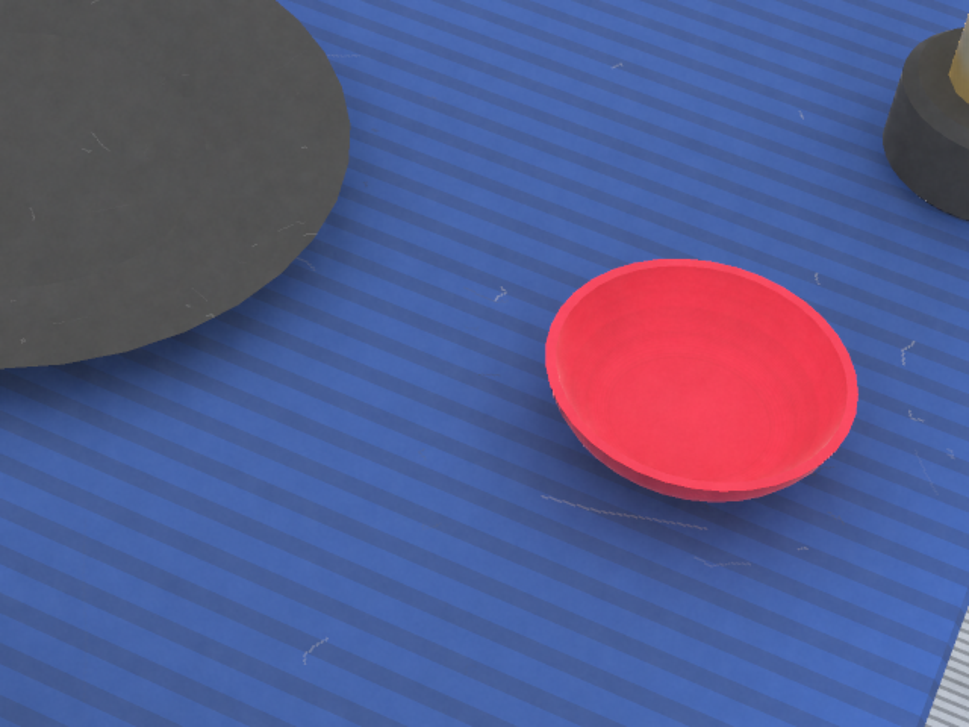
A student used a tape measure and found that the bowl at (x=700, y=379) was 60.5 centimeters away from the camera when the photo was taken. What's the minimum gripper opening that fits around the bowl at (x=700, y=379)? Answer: Roughly 8.5 centimeters.
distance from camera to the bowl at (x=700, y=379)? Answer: 60.5 centimeters.
